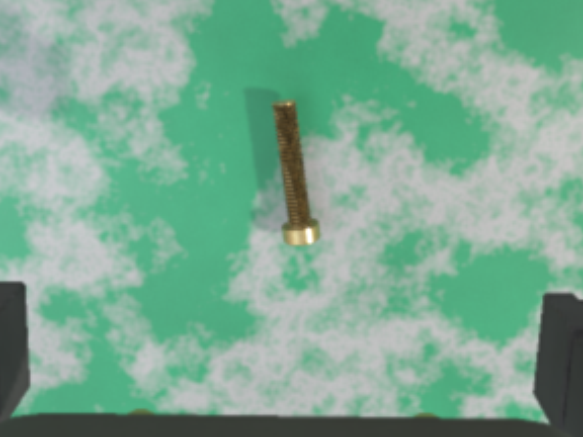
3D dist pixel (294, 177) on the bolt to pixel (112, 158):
6 cm
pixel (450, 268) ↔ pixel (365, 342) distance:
4 cm
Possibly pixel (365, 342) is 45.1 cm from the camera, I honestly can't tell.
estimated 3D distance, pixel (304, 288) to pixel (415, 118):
6.9 cm
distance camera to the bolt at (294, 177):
24.1 cm
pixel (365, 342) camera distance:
27 cm
